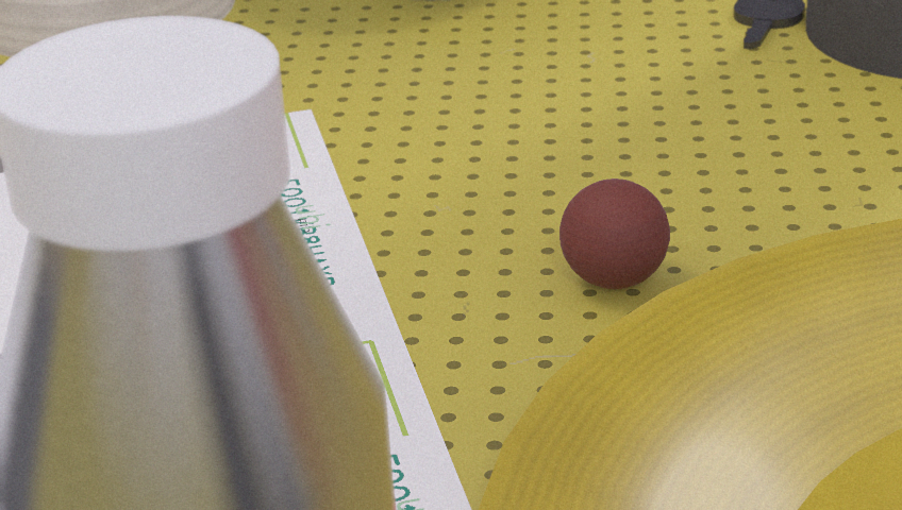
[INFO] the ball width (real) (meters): 0.025
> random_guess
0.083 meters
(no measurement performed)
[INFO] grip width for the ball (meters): 0.025
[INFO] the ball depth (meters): 0.405
